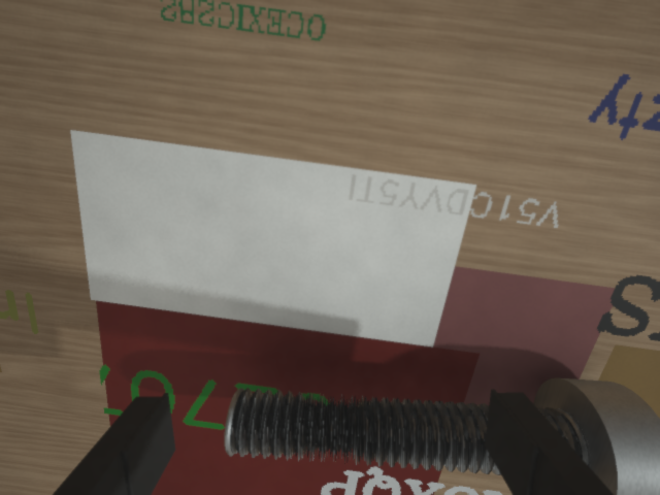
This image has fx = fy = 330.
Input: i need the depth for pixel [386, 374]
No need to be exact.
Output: Approximately 5 inches.
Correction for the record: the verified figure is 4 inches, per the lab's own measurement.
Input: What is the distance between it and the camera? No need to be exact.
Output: That's 4 inches.
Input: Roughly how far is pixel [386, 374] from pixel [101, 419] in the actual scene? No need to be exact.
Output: 4 inches
